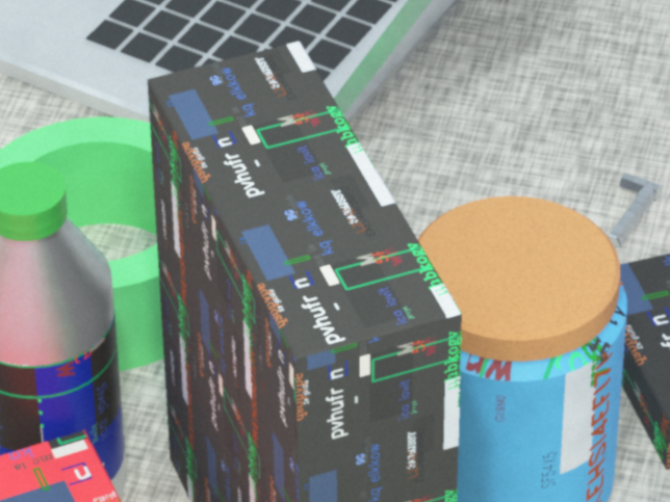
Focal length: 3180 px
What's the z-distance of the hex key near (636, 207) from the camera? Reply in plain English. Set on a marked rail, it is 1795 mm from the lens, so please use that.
The hex key near (636, 207) is at a depth of 1795 mm.
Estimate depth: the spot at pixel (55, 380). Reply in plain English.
Relative to the camera, the spot at pixel (55, 380) sits at a depth of 1557 mm.
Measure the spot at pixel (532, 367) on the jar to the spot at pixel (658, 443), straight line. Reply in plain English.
As the crow flies, the spot at pixel (532, 367) on the jar to the spot at pixel (658, 443) is 160 mm.
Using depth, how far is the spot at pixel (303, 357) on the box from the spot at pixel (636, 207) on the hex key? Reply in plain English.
A straight line from the spot at pixel (303, 357) on the box to the spot at pixel (636, 207) on the hex key would be 483 mm long.
